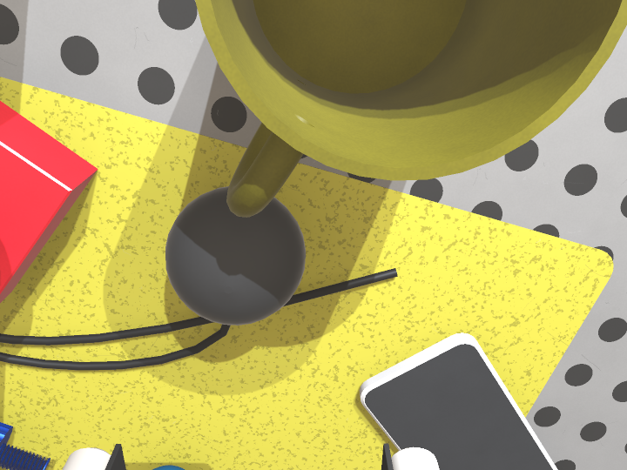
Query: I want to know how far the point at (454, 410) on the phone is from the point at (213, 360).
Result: 13cm.
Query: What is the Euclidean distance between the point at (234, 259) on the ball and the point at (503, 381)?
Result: 17.6cm.
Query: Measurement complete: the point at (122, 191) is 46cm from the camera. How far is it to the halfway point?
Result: 23cm.
